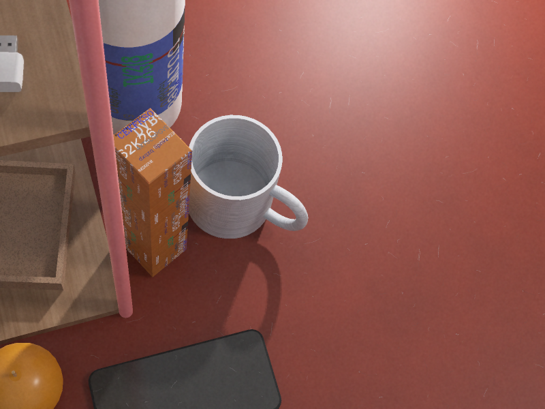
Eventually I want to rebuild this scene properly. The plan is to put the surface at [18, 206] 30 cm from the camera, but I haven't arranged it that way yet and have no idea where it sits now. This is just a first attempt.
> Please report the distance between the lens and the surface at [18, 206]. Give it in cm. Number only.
77
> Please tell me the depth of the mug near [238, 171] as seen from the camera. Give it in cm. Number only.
82
